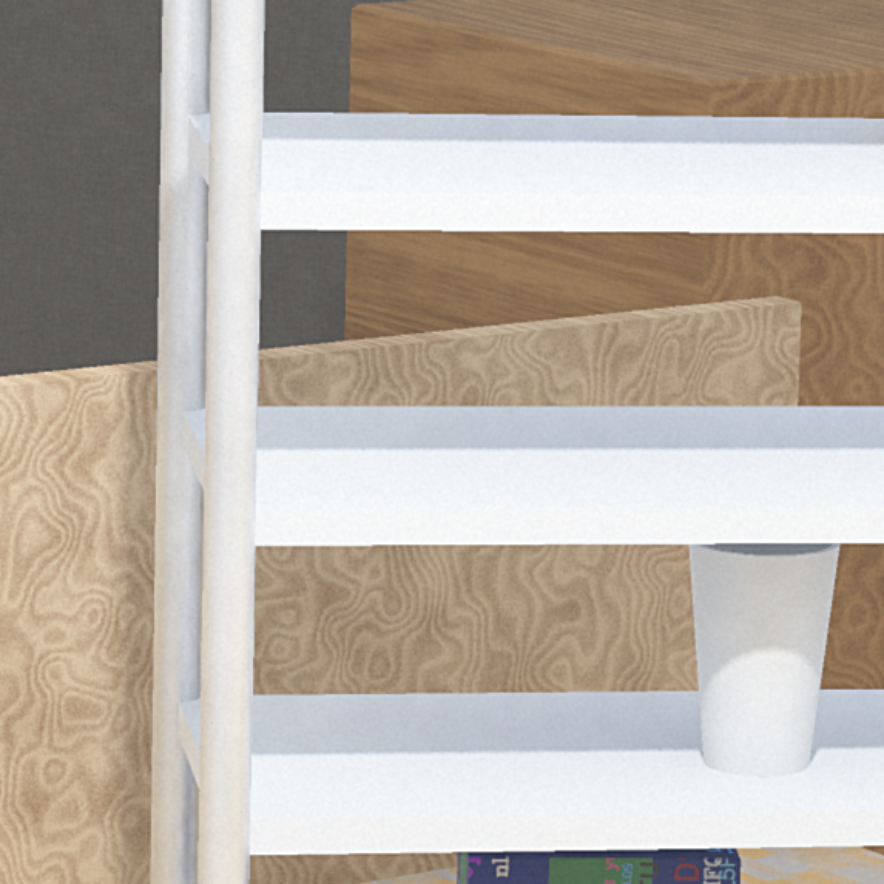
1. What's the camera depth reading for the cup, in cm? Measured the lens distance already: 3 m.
From what you told me, 300 cm.
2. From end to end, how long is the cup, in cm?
11 cm.
